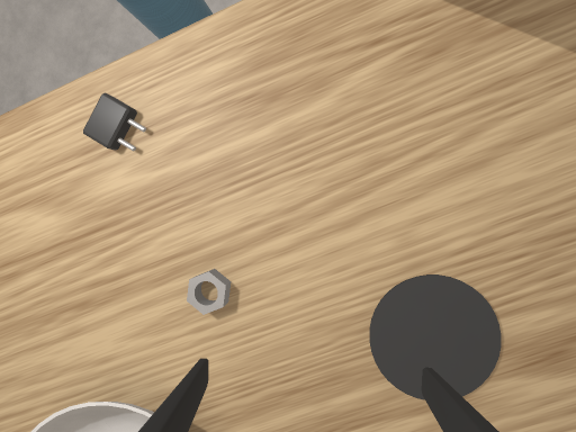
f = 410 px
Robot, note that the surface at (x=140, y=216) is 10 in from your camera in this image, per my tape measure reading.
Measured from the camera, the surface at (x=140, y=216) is 10 in away.
